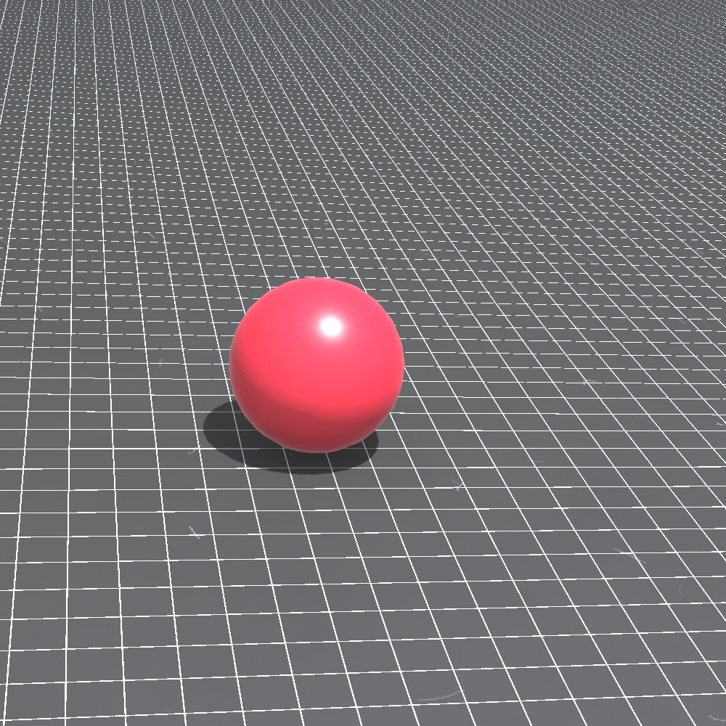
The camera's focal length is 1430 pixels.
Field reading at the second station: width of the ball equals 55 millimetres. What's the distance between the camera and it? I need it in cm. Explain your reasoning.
Real size ≈ 5.5 cm, as given
Edges: (229, 365), (404, 365)
Size in the image = 404 - 229 = 175 px
Depth = focal length · real size / size in the image = 1430 · 5.5 / 175 = 44.9 cm
